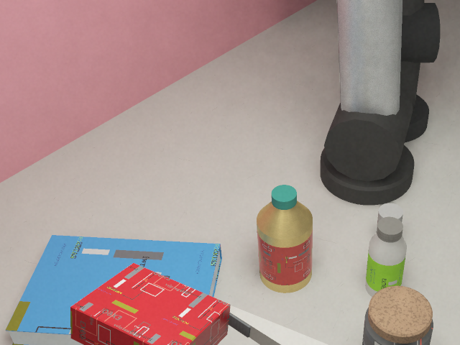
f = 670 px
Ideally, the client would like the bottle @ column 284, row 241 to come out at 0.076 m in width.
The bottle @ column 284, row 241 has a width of 0.066 m.
